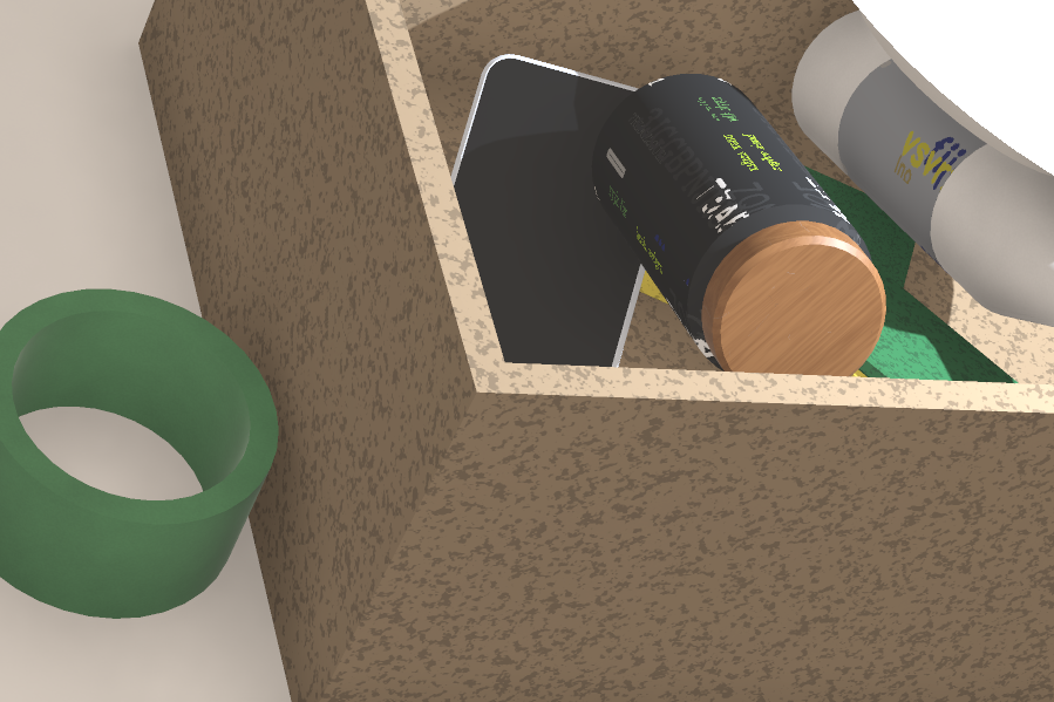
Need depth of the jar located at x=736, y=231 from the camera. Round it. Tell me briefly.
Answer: Depth: 1.2 m.
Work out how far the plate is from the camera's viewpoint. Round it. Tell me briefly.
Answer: Depth: 1.38 m.
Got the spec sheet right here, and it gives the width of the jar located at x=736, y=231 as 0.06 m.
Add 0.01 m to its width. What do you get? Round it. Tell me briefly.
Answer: That would be 0.07 m.
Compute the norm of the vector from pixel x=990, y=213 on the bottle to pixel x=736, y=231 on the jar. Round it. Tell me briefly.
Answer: 0.16 m
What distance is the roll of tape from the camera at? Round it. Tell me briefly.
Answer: It's 1.27 m away.
